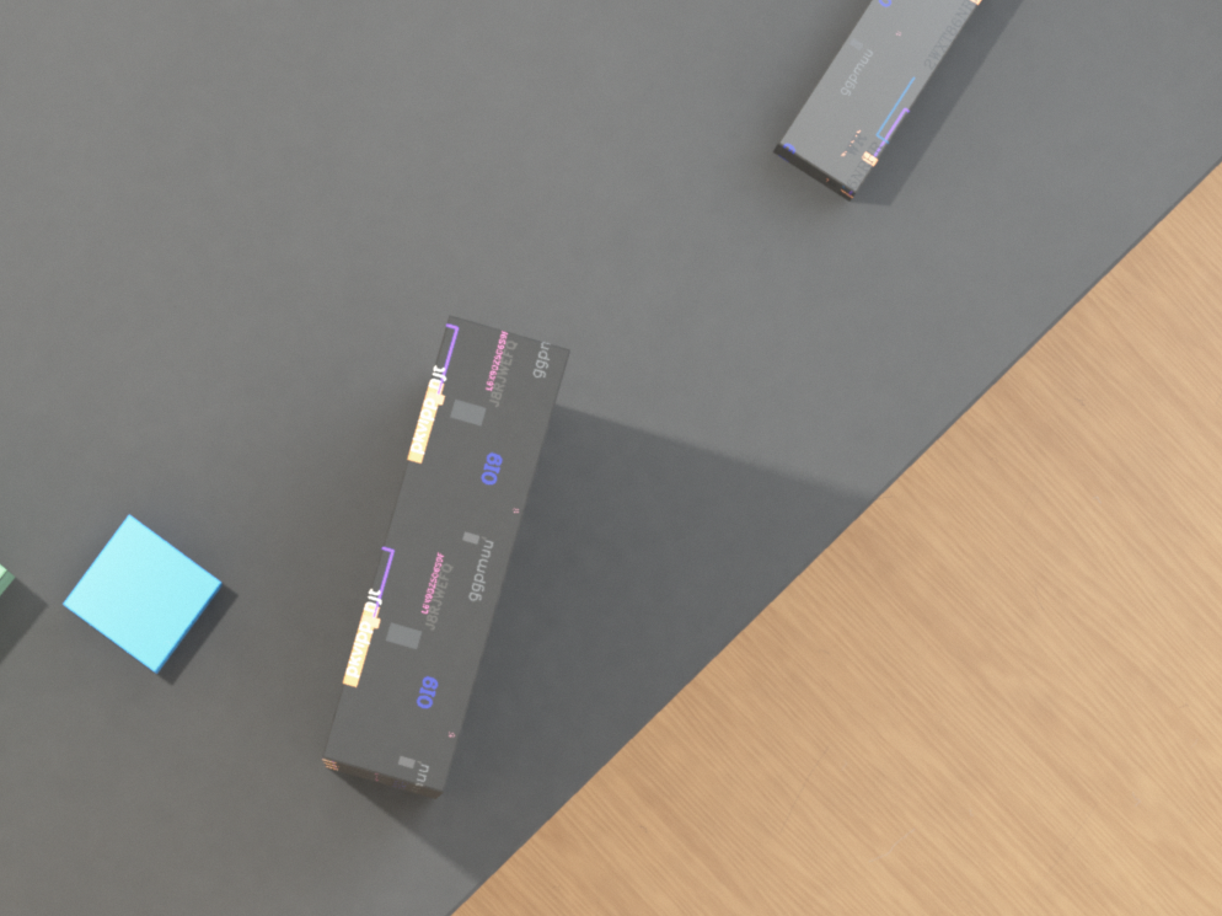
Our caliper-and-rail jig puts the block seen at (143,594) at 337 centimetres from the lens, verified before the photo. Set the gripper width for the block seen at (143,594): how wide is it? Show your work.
Depth ≈ 337.0 cm, as given
Opposite edges: (95, 559), (190, 628)
Apparent size = sqrt((190 - 95)^2 + (628 - 559)^2) = 117 px
Focal length ≈ 5970 px
Physical size = depth * apparent size / focal length = 337.0 * 117 / 5970 = 6.6 cm
